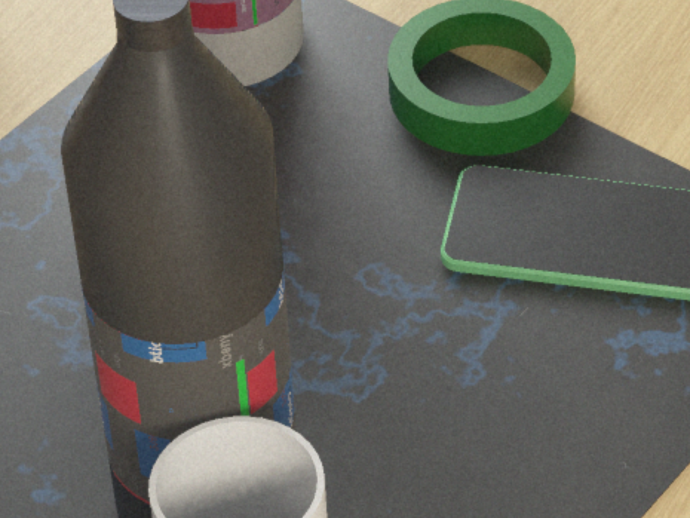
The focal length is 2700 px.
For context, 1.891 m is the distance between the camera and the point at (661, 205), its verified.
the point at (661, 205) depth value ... 1.891 m
